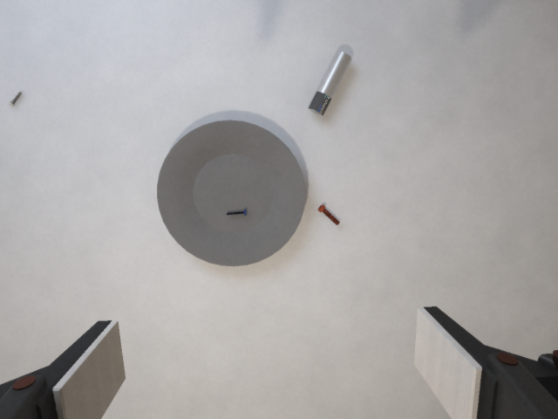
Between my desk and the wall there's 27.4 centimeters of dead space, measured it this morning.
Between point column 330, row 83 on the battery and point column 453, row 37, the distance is 15 centimeters.
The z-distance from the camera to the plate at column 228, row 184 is 36.8 centimeters.
